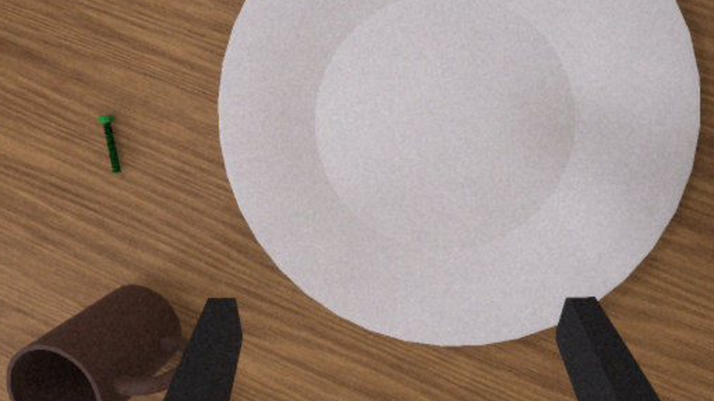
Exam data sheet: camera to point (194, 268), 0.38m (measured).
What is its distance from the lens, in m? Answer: 0.38 meters.
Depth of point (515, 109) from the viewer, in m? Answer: Depth: 0.298 meters.
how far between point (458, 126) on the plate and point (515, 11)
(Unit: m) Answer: 0.068 meters
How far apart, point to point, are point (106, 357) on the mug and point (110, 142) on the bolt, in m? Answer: It comes to 0.138 meters.
